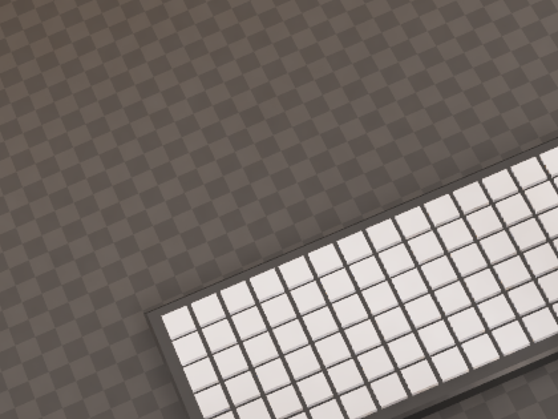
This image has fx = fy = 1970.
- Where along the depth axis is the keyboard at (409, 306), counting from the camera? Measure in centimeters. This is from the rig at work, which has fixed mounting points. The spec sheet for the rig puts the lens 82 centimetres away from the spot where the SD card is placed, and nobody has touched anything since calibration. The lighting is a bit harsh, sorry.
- 115 centimetres
